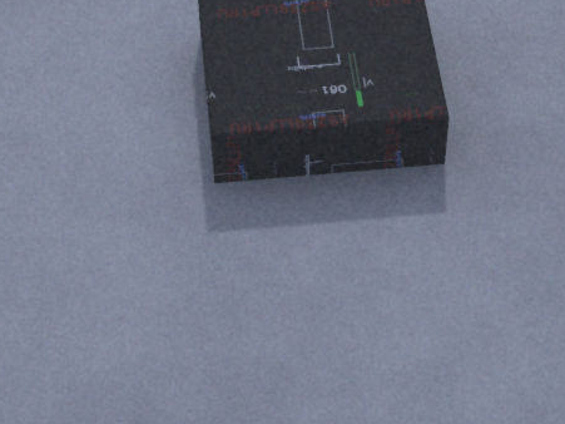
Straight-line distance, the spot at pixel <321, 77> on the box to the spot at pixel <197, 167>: 57 mm.
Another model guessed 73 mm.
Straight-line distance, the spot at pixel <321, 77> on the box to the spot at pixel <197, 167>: 57 mm.
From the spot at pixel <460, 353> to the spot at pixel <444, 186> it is 73 mm.
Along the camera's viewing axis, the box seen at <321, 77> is 626 mm out.
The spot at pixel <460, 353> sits 584 mm from the camera.
